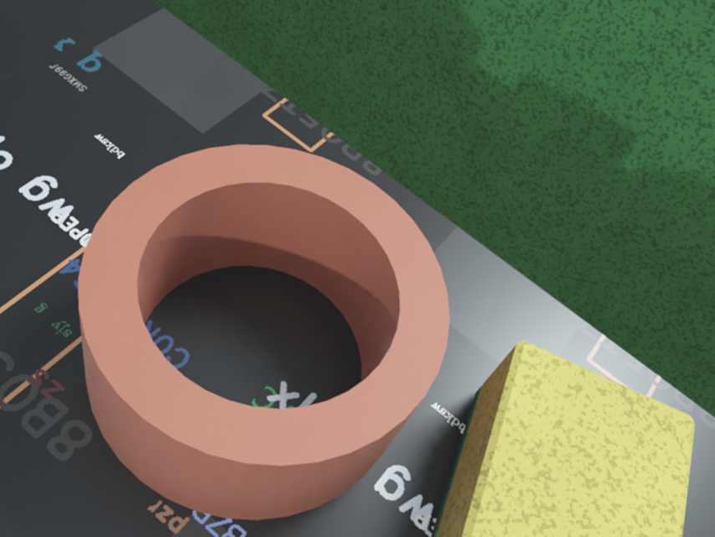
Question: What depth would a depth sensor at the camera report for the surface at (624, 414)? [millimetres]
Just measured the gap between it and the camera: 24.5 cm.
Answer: It's 245 mm, as stated.

